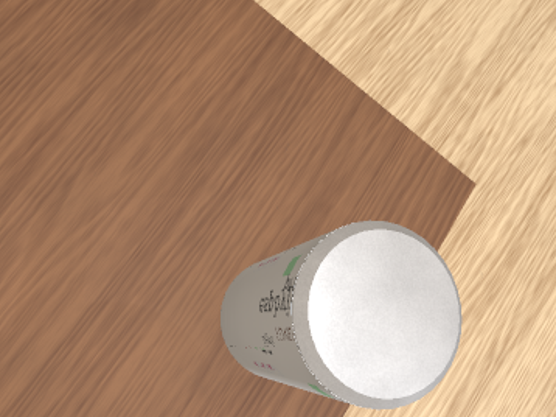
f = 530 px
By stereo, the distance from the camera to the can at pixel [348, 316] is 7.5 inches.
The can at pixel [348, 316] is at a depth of 7.5 inches.
